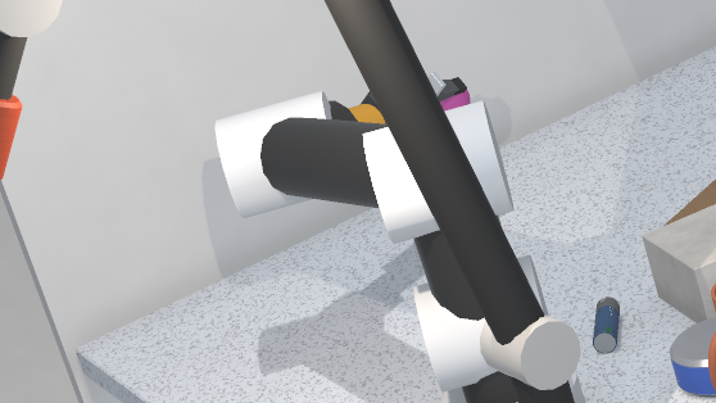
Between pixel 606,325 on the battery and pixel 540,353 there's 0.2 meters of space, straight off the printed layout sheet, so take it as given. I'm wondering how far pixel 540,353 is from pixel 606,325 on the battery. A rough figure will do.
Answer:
I get 0.2 meters.
